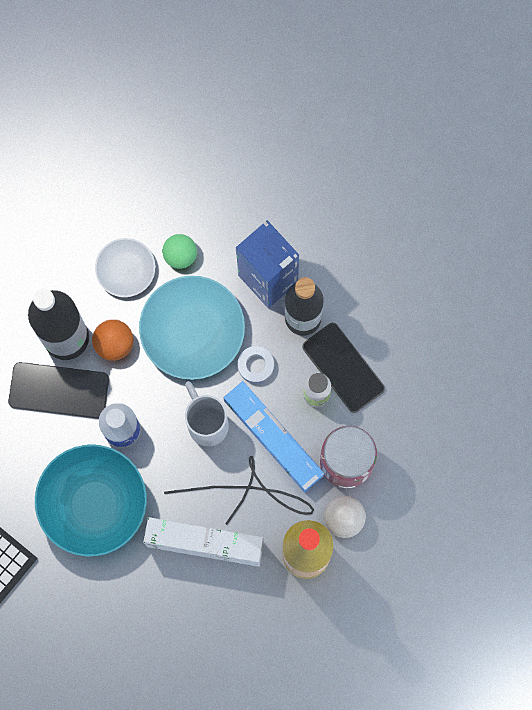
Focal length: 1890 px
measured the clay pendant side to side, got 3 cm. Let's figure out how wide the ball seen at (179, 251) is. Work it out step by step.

Depth ~ 305.4 cm
Edges: (162, 251), (196, 251)
Span in the image = 196 - 162 = 34 px
Actual span = depth * span in the image / focal length = 305.4 * 34 / 1890 = 5.5 cm
